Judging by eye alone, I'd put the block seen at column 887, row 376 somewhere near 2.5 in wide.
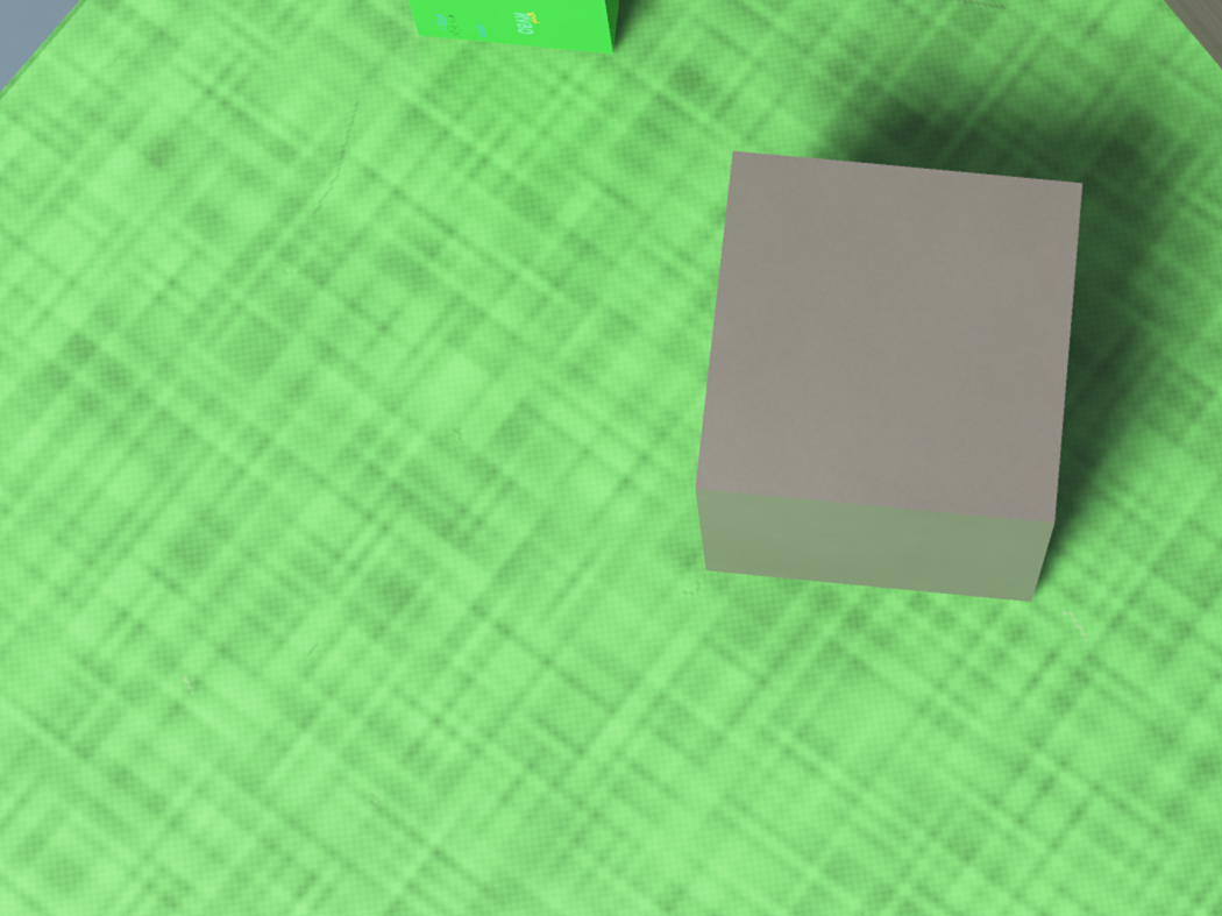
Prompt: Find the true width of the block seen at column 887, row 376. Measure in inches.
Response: 2.3

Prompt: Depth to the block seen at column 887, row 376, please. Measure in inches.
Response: 21.7

